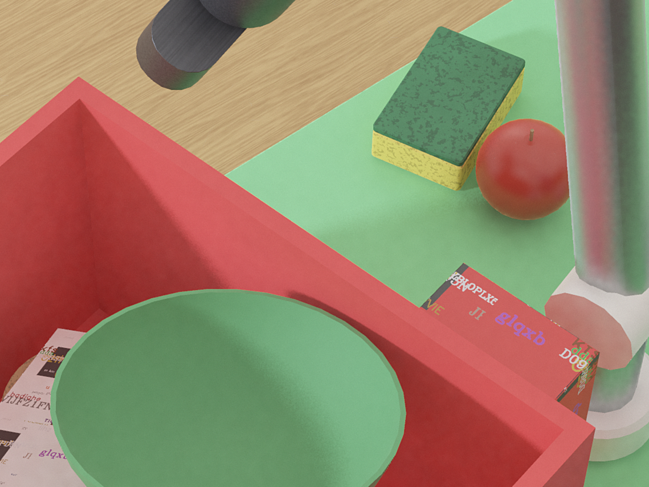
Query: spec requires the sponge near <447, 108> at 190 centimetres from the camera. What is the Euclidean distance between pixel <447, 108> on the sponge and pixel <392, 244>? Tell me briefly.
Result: 11 centimetres or so.
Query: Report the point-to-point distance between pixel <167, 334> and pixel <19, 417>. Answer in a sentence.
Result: It's about 11 centimetres.
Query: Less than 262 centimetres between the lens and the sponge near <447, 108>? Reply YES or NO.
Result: YES
